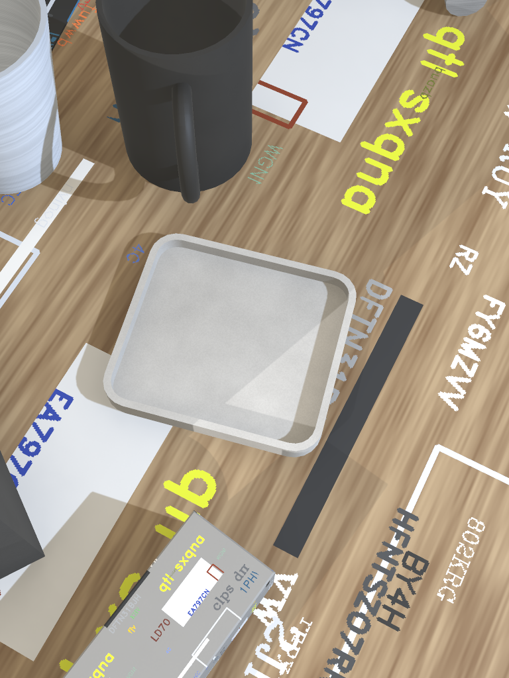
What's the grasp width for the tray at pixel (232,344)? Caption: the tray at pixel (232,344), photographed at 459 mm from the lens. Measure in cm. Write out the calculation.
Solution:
Distance from the camera = 45.9 cm, as given
Edges: (126, 315), (337, 370)
Apparent span = sqrt((337 - 126)^2 + (370 - 315)^2) = 218 px
Focal length ≈ 860 px
Real span = distance from the camera * apparent span / focal length = 45.9 * 218 / 860 = 11.6 cm
